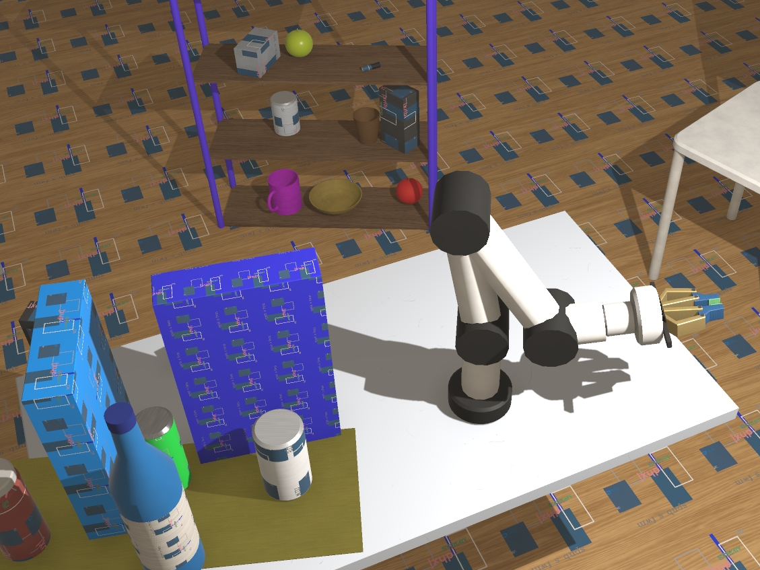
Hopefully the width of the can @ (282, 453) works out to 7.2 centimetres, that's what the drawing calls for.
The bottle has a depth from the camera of 103.8 centimetres.
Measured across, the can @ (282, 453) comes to 6.4 centimetres.
